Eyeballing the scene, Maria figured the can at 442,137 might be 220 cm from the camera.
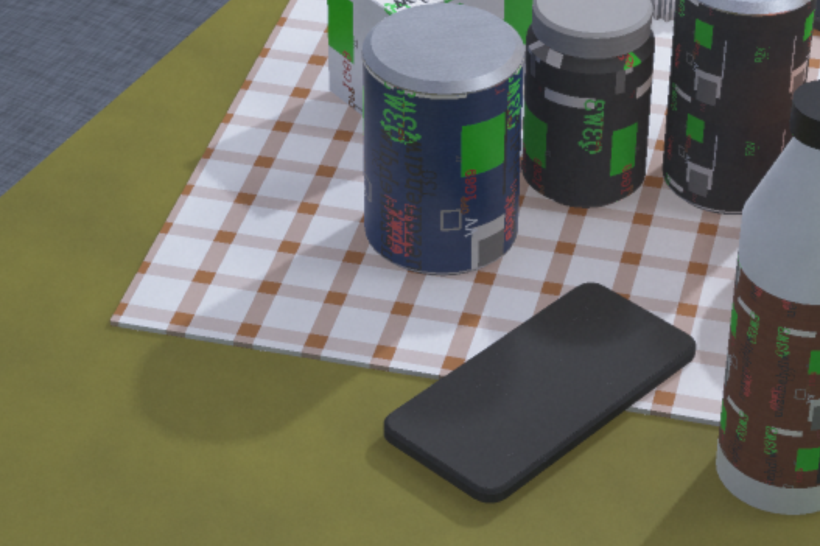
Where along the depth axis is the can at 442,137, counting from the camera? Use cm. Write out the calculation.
Actual size: about 7.2 cm
Endpoints: (363, 139), (520, 139)
Size in pixels = 520 - 363 = 157 px
Focal length: about 2380 px
Distance = focal length * actual size / size in pixels = 2380 * 7.2 / 157 = 109.1 cm
